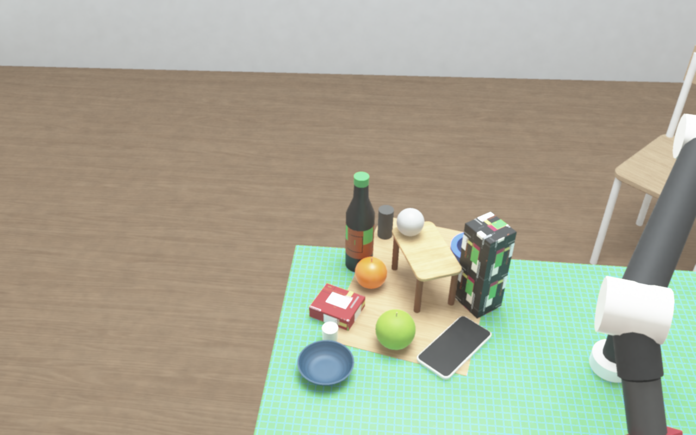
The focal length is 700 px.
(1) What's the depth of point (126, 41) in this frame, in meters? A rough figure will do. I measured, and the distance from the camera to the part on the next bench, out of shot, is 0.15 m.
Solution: 4.2 m.
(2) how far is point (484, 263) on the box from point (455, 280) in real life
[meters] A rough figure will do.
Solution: 0.1 m.
